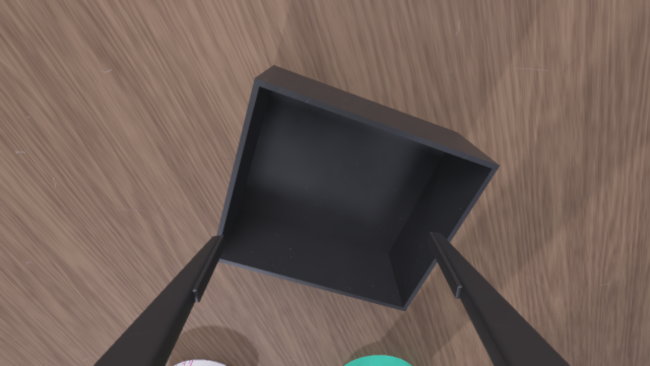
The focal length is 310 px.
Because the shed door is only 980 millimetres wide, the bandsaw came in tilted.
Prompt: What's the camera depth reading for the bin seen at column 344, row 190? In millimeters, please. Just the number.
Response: 230

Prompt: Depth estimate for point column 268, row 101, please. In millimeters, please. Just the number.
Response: 202

